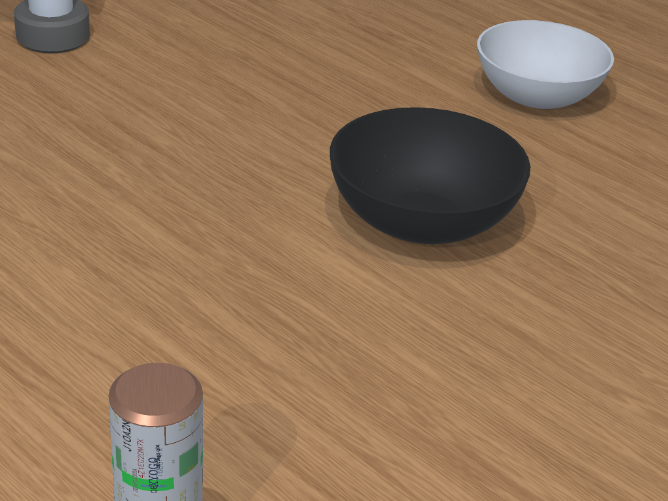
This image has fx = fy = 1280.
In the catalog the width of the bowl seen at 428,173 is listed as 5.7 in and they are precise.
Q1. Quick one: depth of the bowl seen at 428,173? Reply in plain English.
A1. It's 39.9 in away.

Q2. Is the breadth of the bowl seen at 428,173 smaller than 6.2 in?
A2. yes

